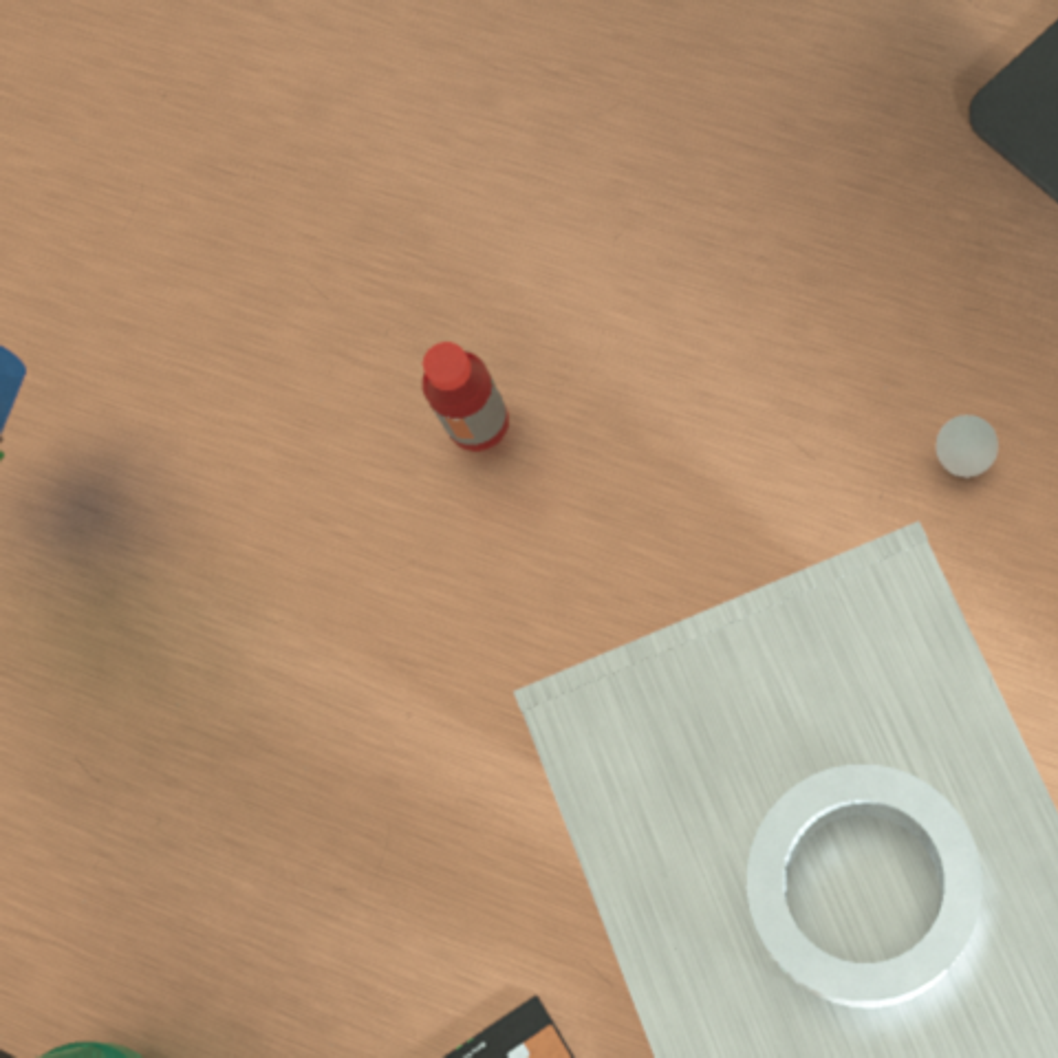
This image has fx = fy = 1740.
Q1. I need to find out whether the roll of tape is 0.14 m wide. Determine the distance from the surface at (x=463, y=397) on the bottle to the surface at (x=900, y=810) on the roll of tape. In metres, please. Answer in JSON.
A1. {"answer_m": 0.488}

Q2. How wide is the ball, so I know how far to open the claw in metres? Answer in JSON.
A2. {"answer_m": 0.04}

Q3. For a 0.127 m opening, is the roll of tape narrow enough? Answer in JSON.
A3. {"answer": true}

